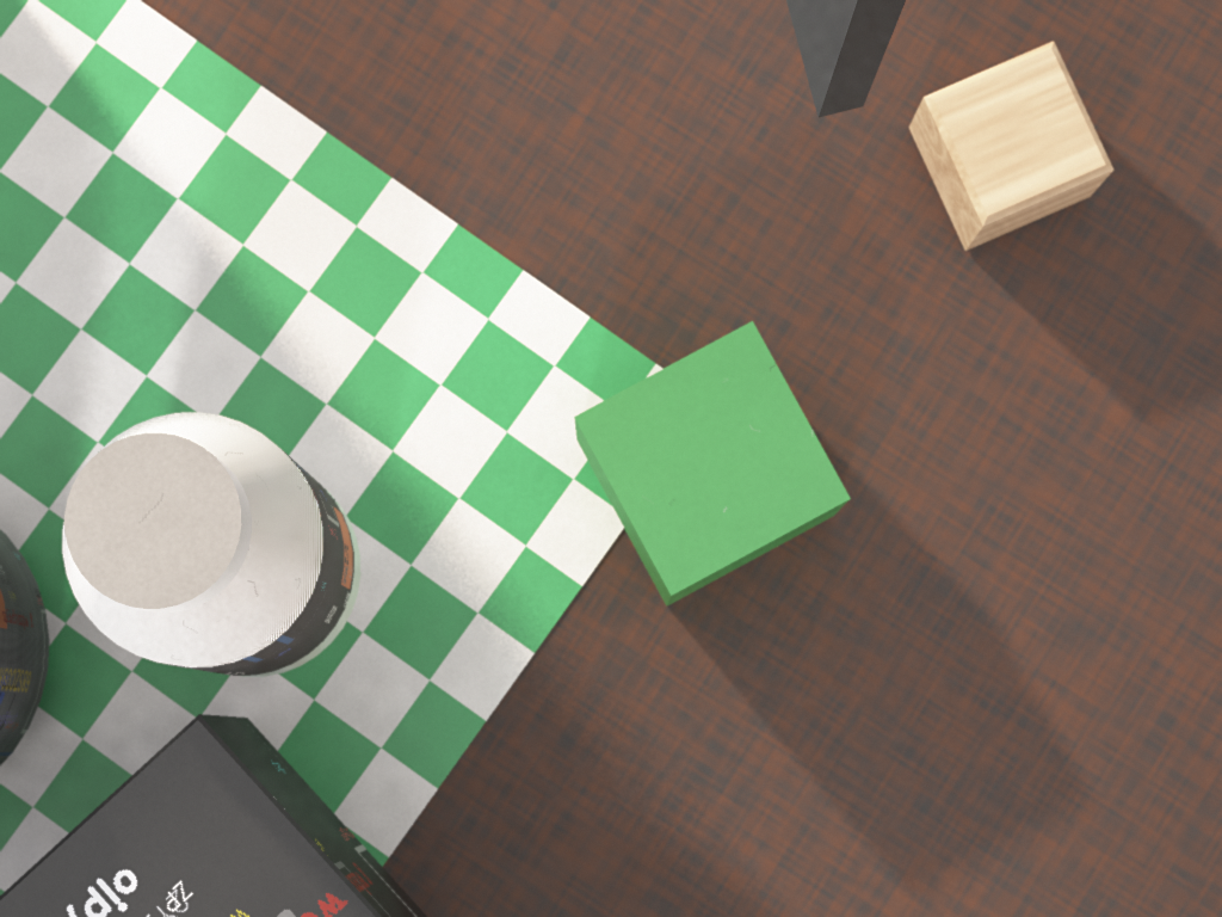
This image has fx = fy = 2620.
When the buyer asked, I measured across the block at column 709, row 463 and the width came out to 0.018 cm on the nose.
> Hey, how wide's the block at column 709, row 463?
It looks closer to 4.3 cm, so I'd double-check that 0.018 cm.
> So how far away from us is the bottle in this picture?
Roughly 44.2 cm from the viewpoint.
